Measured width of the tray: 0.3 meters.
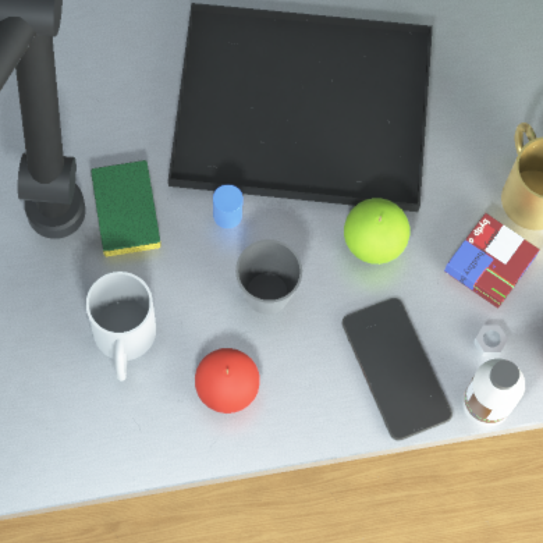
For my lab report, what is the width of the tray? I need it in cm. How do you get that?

True size ≈ 30.0 cm (as stated)
So the width is 30.0 cm.
